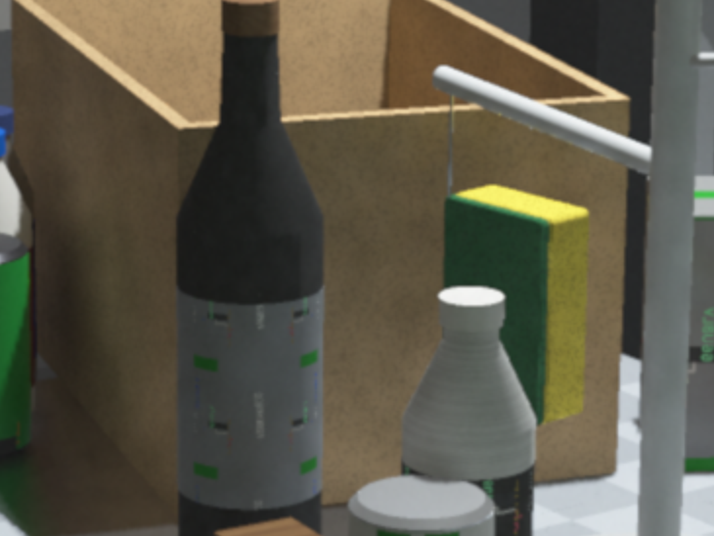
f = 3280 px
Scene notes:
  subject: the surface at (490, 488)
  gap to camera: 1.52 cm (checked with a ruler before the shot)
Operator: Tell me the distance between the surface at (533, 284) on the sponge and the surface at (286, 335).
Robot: Approx. 0.13m.
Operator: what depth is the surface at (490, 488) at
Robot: That 1.52 cm doesn't fit this picture. I'd estimate 1.52m.
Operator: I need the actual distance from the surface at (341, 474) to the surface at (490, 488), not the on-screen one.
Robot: Approx. 0.31m.
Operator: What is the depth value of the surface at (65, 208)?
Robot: Approx. 1.99m.
